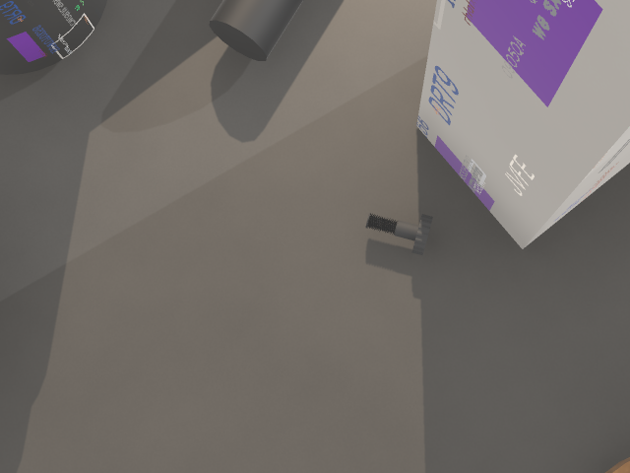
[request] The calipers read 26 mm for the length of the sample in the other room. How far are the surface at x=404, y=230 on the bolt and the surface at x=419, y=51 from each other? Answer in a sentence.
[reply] I'd say 73 mm.
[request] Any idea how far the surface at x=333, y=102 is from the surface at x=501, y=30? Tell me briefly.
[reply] Close to 133 mm.
